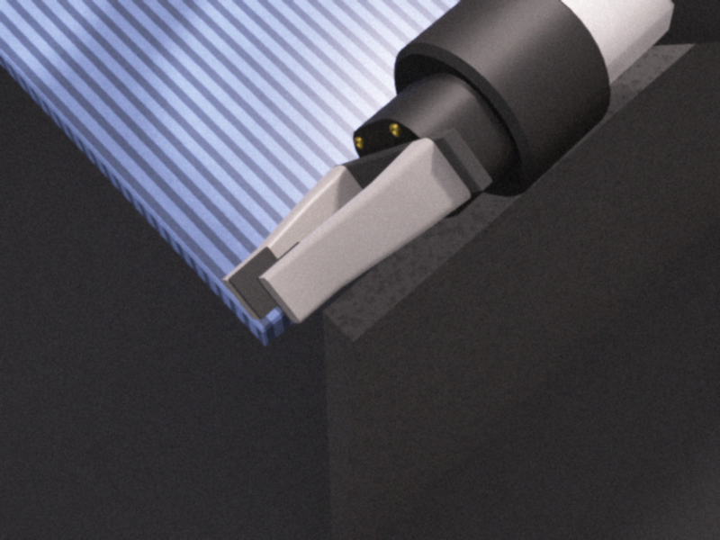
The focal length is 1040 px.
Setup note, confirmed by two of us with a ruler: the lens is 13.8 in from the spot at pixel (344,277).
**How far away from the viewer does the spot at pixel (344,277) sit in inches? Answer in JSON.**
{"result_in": 13.8}

